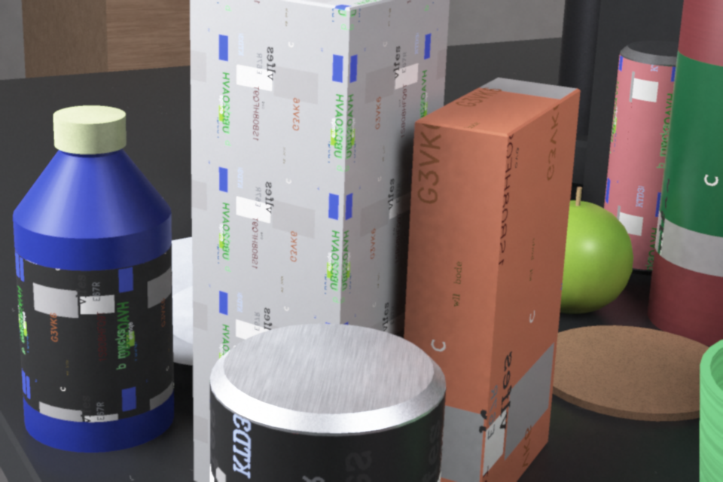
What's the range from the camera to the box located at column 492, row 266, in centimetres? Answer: 50.1 cm
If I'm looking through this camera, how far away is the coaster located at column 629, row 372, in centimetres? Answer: 67.5 cm
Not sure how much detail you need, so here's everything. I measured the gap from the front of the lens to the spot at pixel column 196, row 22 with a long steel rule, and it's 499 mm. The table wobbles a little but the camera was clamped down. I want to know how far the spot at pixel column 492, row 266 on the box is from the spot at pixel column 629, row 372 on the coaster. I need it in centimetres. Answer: 20.2 cm
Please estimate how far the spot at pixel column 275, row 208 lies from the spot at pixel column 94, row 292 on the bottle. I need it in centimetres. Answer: 10.5 cm
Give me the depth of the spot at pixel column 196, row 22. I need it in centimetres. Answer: 49.9 cm
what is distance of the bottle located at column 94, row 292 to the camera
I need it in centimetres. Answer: 56.2 cm
